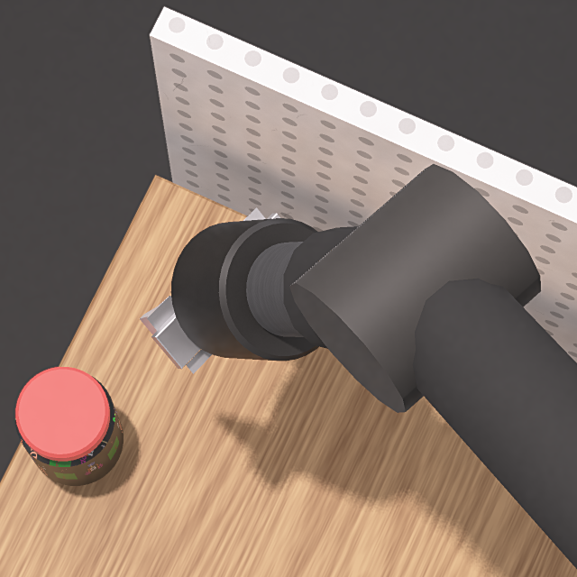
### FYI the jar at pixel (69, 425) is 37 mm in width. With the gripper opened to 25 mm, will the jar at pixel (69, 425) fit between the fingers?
Nope

